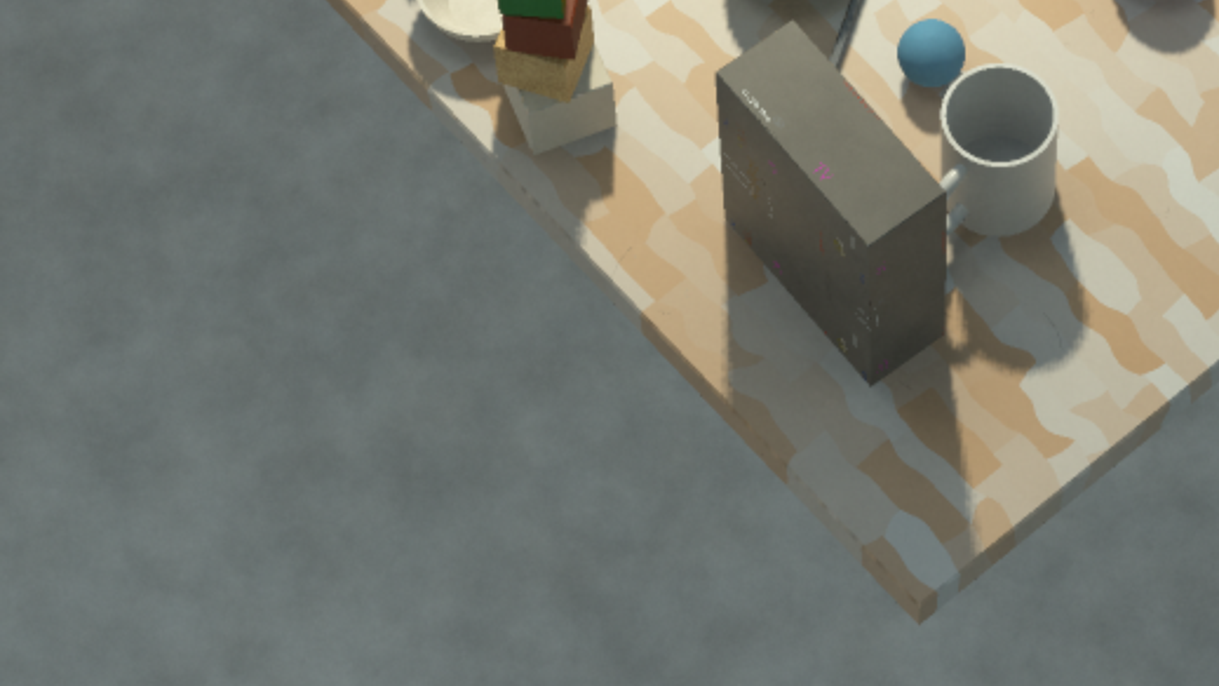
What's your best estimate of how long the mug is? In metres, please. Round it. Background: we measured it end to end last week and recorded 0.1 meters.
0.1 meters, as you mentioned.

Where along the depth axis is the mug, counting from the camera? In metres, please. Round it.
3.2 meters.

